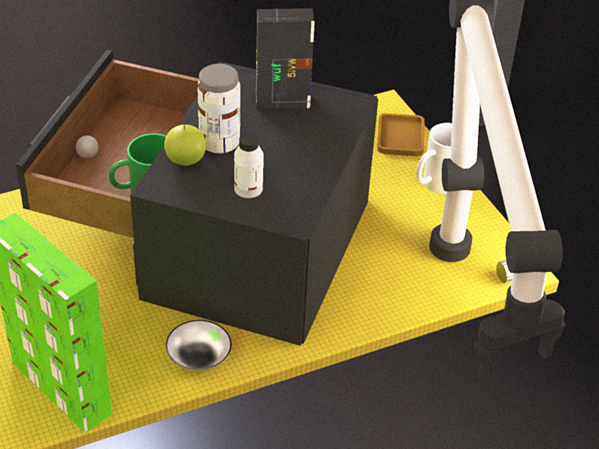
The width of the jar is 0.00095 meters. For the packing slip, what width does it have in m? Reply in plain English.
Roughly 0.06 meters. The 0.00095 meters figure must have the wrong number or unit.
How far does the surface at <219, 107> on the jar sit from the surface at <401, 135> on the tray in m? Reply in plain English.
Around 0.59 meters, point to point.
